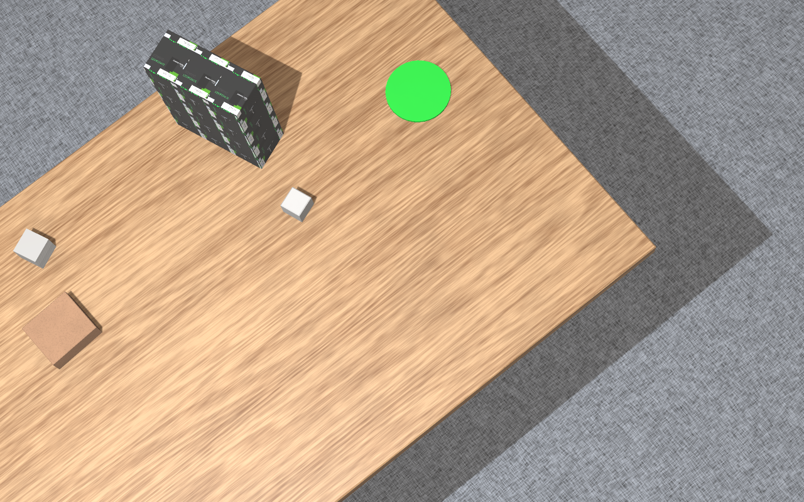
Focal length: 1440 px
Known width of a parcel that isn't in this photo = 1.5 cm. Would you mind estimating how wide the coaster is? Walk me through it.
Distance from the camera ~ 211.0 cm
Endpoints: (385, 91), (450, 91)
Span in the image = 450 - 385 = 65 px
Real span = distance from the camera * span in the image / focal length = 211.0 * 65 / 1440 = 9.5 cm
